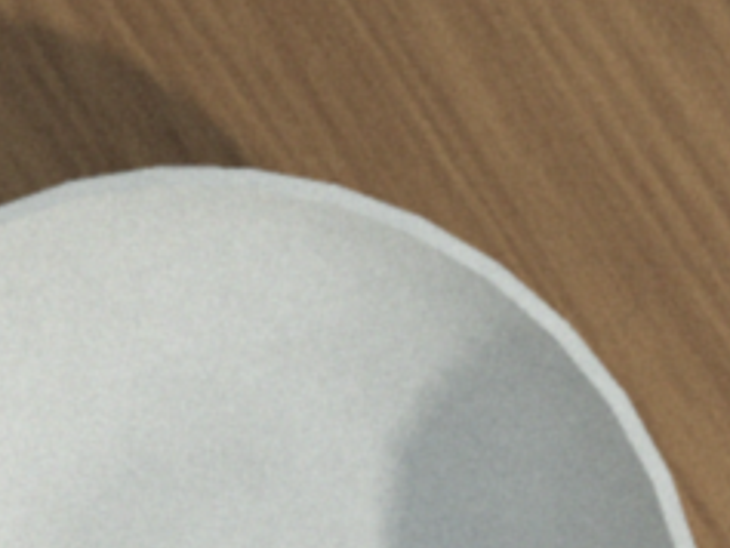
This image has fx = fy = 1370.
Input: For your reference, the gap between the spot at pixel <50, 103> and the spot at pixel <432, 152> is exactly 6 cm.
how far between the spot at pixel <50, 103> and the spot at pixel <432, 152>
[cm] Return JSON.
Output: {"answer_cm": 6}
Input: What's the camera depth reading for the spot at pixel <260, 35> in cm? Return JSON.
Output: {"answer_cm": 21.4}
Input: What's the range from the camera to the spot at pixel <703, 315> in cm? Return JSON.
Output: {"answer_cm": 21.2}
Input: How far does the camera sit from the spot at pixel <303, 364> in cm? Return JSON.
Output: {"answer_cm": 20.7}
